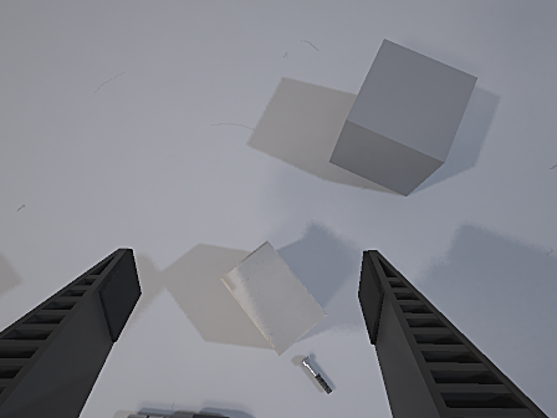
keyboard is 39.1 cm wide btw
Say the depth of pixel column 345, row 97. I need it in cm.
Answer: 23.2 cm
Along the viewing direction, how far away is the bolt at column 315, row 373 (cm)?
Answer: 18.3 cm
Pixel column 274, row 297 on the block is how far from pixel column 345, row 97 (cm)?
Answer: 13.2 cm
